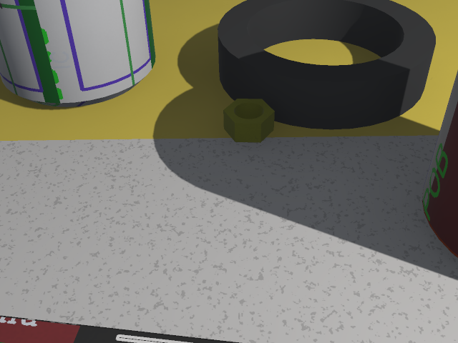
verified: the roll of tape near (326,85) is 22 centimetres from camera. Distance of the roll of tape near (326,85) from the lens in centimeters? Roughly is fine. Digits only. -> 22
